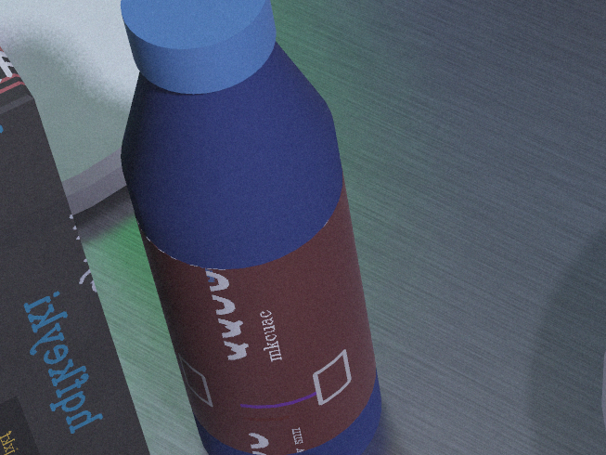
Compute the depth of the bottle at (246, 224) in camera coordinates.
approximately 45 cm

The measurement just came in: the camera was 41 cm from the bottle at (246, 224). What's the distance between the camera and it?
41 cm

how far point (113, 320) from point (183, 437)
approximately 4 cm

